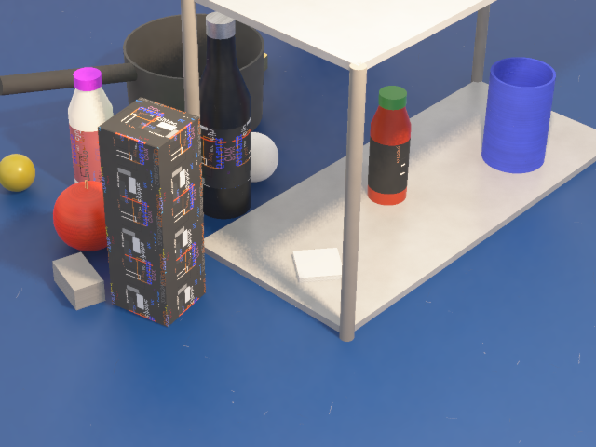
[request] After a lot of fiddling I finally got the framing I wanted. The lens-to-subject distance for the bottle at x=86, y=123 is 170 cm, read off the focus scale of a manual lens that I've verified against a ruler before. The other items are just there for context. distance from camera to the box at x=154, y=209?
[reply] 146 cm
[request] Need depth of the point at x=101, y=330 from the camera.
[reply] 154 cm
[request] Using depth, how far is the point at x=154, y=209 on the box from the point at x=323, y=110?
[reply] 55 cm
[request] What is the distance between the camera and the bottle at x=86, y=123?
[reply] 170 cm
